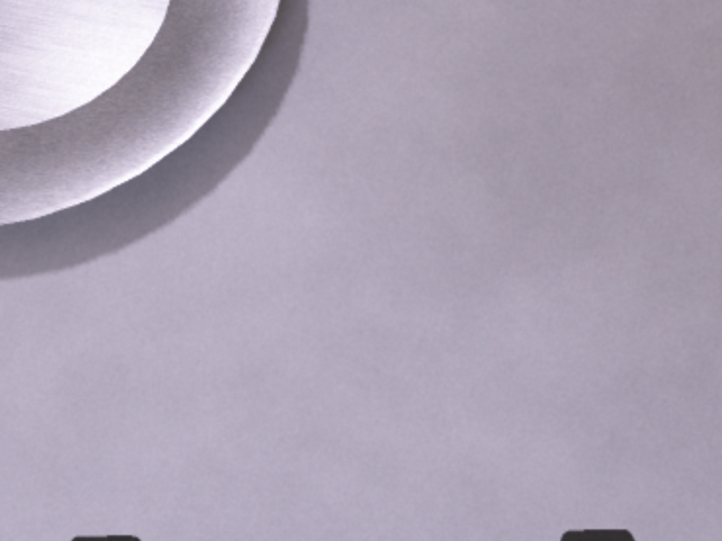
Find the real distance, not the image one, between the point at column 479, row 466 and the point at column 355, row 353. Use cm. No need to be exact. approximately 6 cm
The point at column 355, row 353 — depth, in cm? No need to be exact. approximately 29 cm
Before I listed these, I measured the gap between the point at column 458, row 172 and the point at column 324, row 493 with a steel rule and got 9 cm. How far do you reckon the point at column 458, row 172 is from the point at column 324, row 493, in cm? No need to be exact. 9 cm
